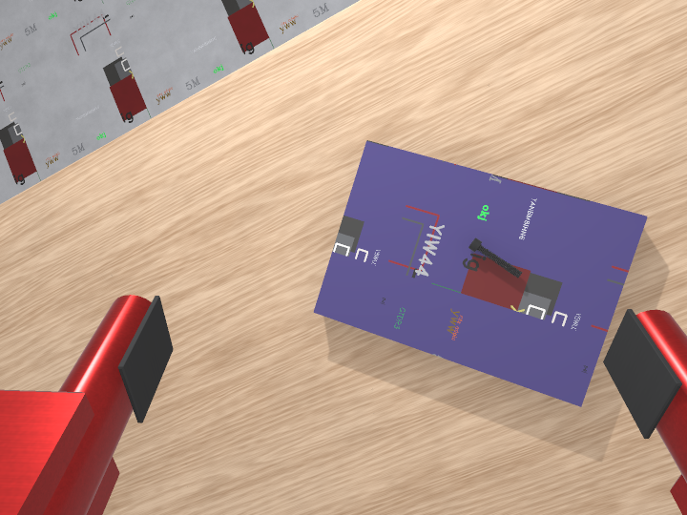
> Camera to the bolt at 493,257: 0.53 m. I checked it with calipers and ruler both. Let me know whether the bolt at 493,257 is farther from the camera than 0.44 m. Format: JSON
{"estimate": true}
